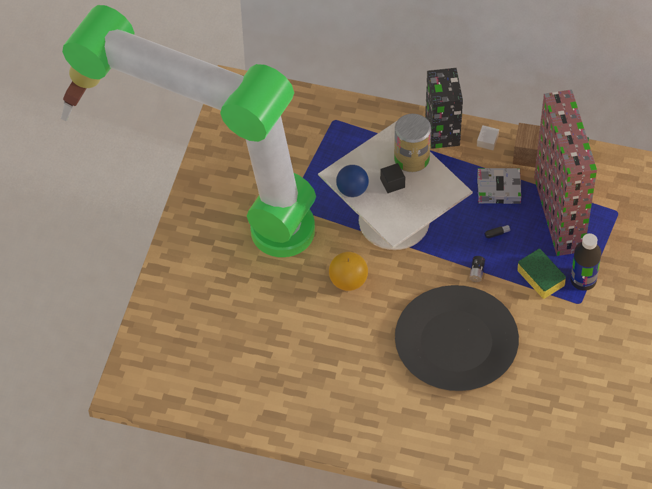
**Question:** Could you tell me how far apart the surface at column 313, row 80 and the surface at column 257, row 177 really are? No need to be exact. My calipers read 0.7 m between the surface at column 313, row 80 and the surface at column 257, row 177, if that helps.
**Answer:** 0.7 m

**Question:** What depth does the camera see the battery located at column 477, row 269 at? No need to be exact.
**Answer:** approximately 3.8 m

